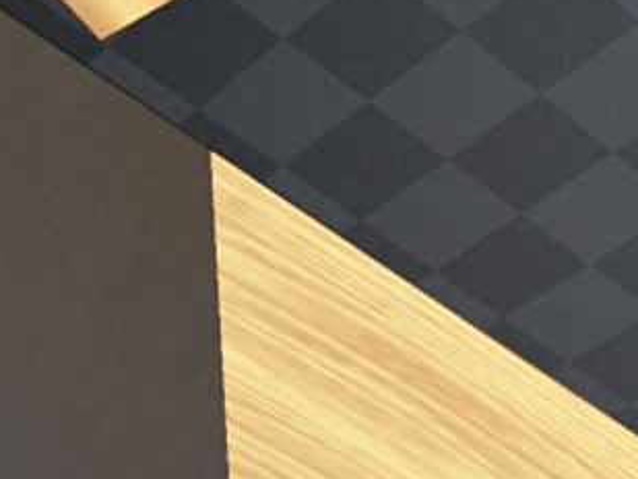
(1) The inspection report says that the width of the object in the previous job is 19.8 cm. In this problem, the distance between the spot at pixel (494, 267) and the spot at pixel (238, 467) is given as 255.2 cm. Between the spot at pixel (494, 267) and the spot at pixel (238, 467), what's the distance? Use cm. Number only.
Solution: 255.2
